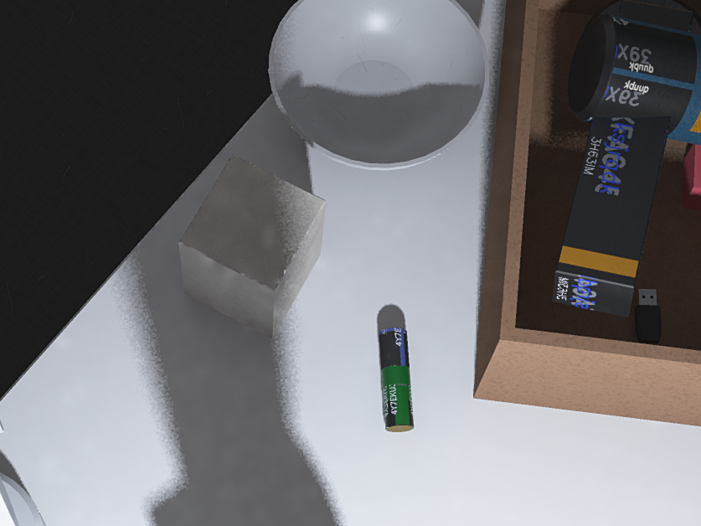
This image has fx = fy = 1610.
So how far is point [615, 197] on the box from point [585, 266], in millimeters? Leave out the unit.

50

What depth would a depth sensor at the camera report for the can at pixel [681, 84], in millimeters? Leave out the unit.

964

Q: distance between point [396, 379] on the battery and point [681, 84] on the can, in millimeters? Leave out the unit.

254

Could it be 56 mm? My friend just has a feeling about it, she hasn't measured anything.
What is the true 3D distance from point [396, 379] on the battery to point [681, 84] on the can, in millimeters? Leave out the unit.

254

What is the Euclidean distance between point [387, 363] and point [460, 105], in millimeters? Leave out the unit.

190

